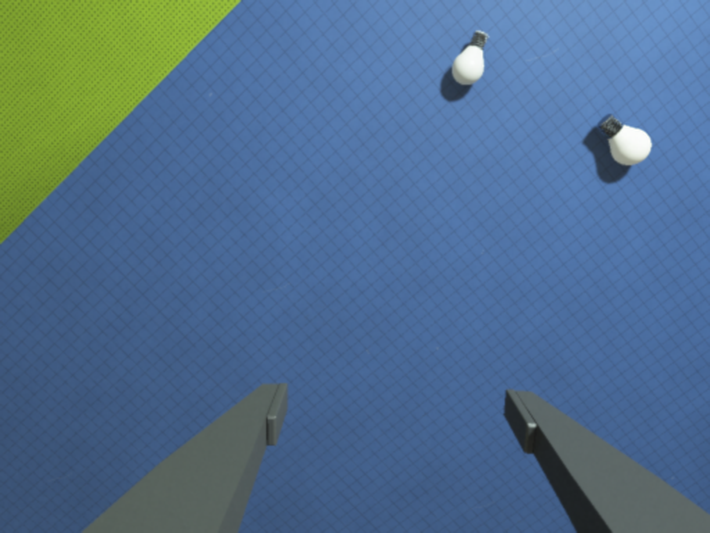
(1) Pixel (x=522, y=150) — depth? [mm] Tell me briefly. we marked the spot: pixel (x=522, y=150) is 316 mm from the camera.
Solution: Measured from the camera, pixel (x=522, y=150) is 316 mm away.
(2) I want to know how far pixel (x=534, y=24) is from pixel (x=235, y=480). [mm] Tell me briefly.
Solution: The 3D distance between pixel (x=534, y=24) and pixel (x=235, y=480) comes to 311 mm.
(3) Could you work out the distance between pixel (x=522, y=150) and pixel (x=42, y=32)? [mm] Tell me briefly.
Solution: Measured in 3D, the distance from pixel (x=522, y=150) to pixel (x=42, y=32) is 1038 mm.
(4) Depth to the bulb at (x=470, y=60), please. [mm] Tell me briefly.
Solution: The bulb at (x=470, y=60) is at a depth of 289 mm.
